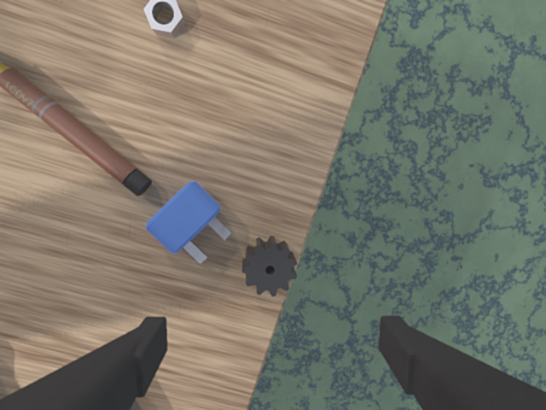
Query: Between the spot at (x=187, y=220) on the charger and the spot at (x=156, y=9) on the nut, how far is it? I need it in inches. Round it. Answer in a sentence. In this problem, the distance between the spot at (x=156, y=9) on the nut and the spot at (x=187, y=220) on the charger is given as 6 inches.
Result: It comes to 6 inches.
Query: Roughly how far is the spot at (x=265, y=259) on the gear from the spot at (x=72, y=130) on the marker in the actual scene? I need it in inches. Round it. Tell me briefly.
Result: 7 inches
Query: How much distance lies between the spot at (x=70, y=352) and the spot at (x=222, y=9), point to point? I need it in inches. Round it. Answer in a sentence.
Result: It comes to 12 inches.
